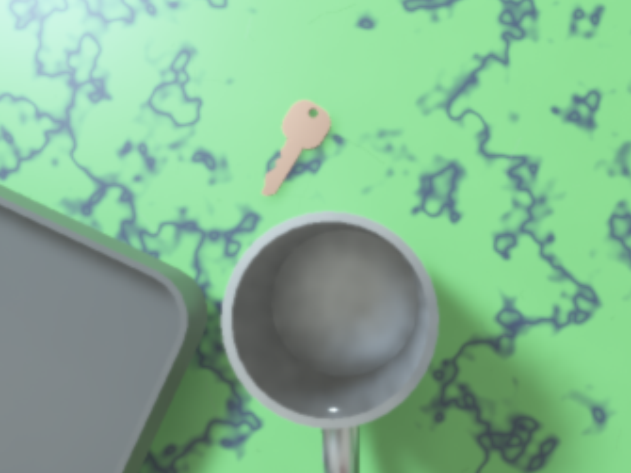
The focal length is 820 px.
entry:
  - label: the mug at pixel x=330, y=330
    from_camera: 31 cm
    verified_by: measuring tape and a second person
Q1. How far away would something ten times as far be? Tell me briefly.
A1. That comes to 310 cm.

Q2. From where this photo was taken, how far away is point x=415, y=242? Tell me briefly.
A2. The depth of point x=415, y=242 is 31.2 cm.

